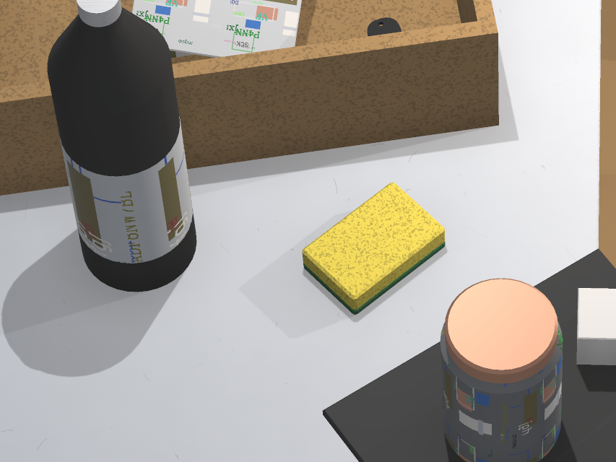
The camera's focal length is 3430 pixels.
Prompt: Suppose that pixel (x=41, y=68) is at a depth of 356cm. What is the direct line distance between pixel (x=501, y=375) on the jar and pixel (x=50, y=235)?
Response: 80cm

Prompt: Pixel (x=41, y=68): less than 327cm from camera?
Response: No

